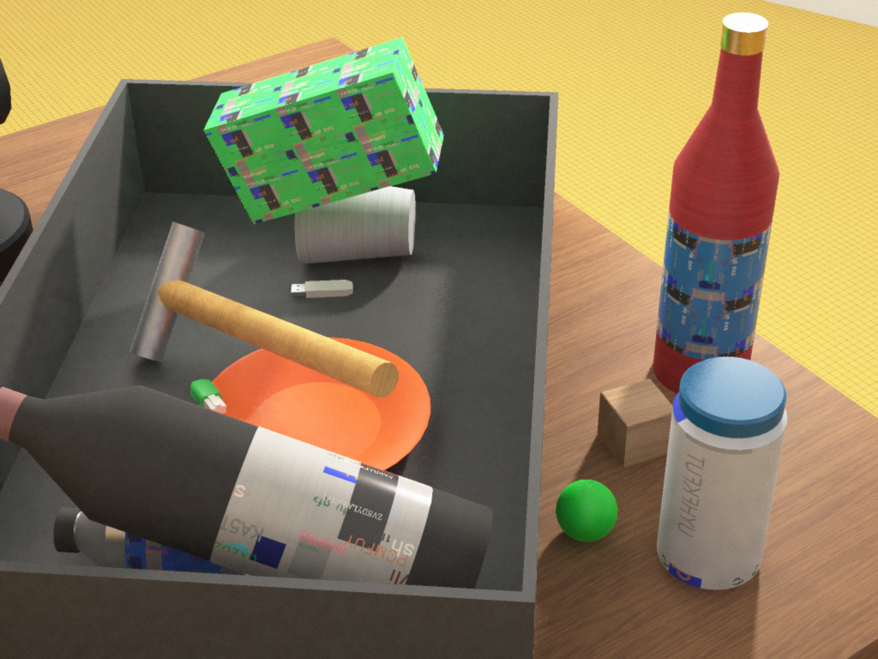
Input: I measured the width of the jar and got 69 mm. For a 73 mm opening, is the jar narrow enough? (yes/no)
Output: Yes.
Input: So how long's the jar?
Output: 158 mm.
